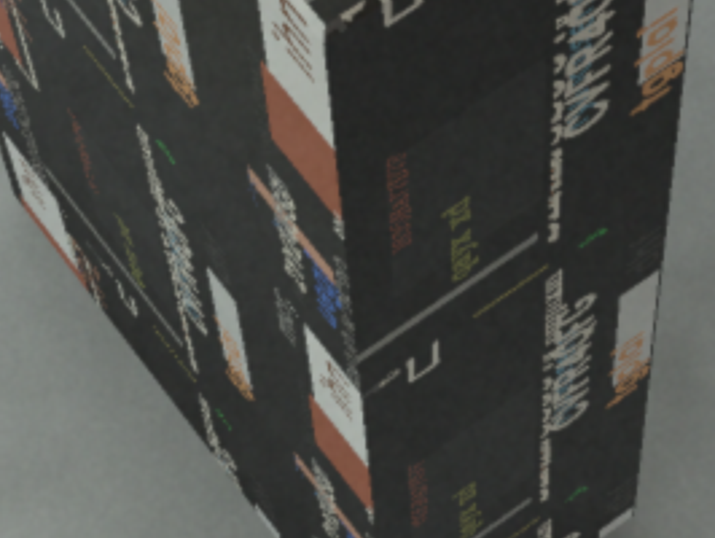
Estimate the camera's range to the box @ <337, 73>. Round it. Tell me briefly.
0.25 meters, roughly.
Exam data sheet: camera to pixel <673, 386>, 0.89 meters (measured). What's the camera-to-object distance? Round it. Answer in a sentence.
The camera is 0.89 meters from pixel <673, 386>.
